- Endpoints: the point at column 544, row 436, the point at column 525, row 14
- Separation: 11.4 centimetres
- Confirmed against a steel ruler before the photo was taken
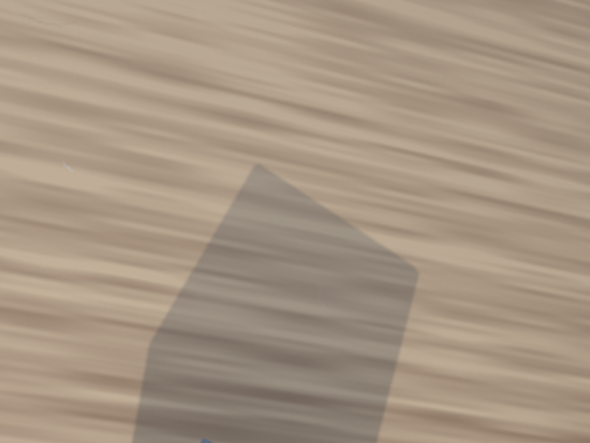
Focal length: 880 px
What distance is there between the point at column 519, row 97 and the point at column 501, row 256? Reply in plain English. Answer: The point at column 519, row 97 and the point at column 501, row 256 are 4.4 centimetres apart.
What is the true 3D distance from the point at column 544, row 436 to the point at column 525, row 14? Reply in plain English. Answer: Straight-line distance, the point at column 544, row 436 to the point at column 525, row 14: 11.4 centimetres.
